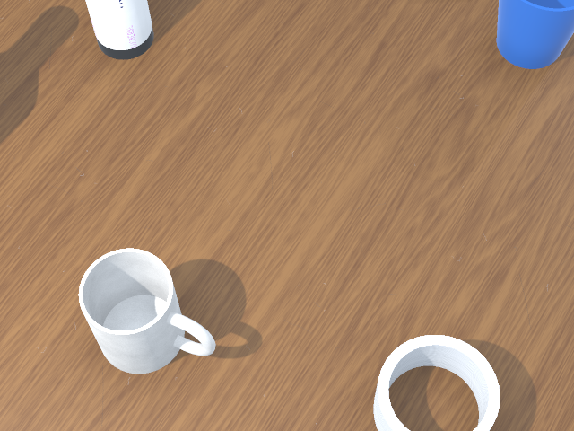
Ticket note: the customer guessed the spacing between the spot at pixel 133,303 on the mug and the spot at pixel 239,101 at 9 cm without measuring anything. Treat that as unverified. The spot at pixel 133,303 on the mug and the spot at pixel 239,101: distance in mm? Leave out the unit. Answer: 225
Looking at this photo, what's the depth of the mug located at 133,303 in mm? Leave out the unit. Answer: 846
